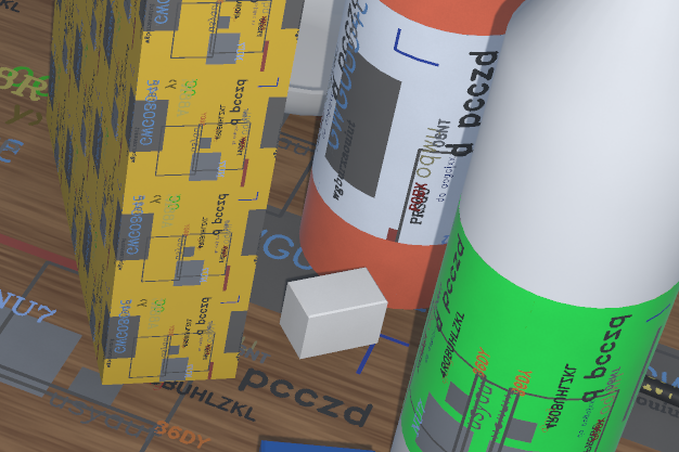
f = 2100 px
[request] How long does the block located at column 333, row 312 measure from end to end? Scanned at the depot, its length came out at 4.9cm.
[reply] 4.9cm
